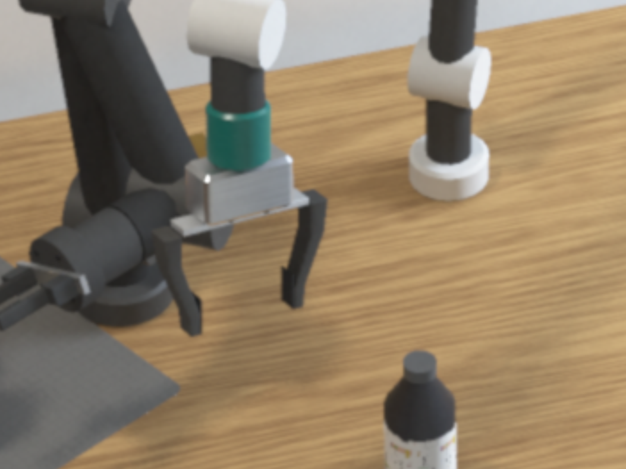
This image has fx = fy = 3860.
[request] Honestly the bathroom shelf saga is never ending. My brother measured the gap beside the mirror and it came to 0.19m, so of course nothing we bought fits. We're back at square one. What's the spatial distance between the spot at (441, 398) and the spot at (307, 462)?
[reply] 0.19m
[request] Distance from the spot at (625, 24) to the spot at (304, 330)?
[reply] 0.58m
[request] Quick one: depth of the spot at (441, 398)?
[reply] 3.41m
